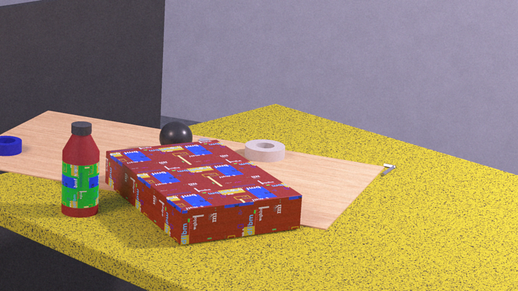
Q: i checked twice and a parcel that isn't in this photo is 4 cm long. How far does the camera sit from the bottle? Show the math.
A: Physical size: about 14.2 cm
Edges: (79, 217), (81, 121)
Apparent size = sqrt((81 - 79)^2 + (217 - 121)^2) = 96 px
Focal length: about 1380 px
Depth = focal length * physical size / apparent size = 1380 * 14.2 / 96 = 204.1 cm
